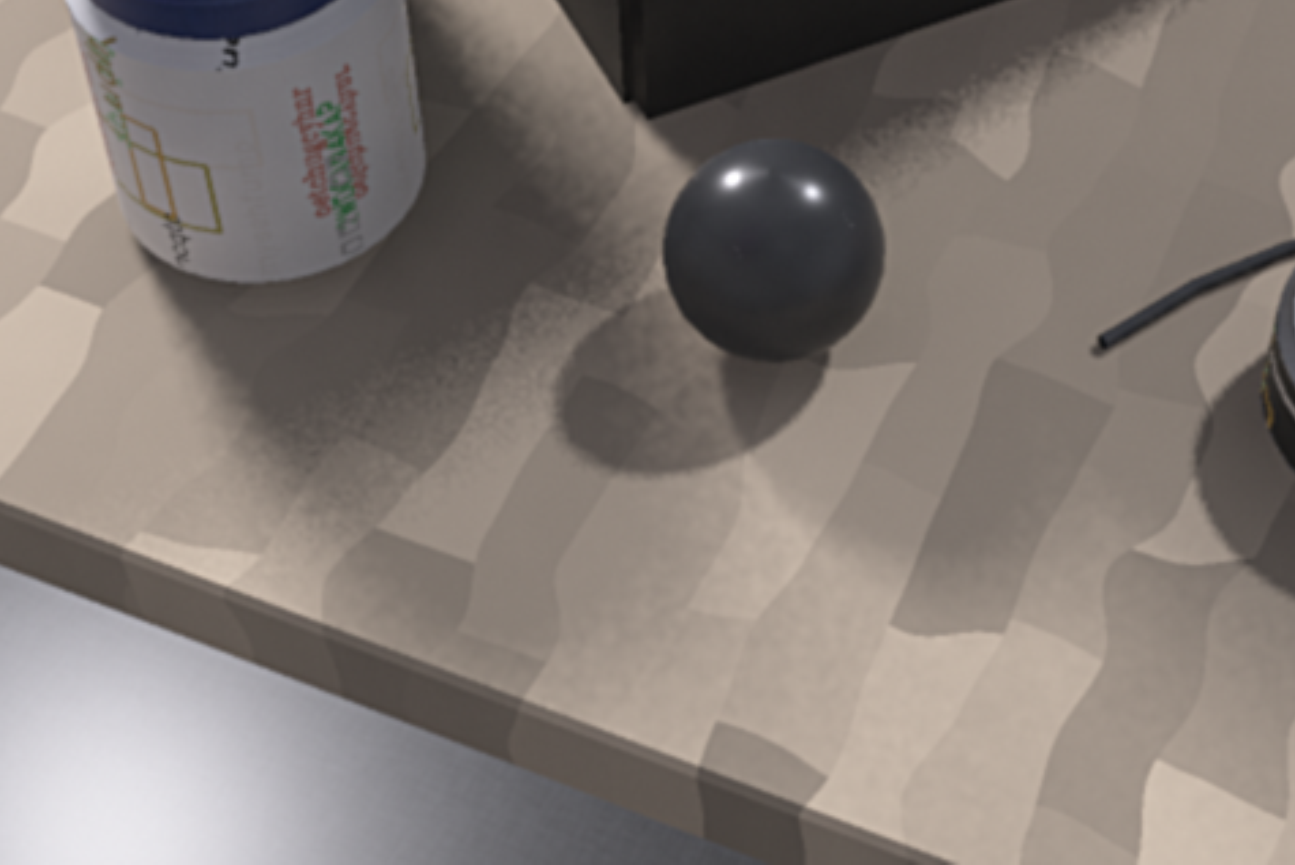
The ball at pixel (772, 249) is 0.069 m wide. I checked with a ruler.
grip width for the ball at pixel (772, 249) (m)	0.069
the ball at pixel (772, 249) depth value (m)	0.776
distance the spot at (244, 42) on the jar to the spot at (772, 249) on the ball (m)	0.172
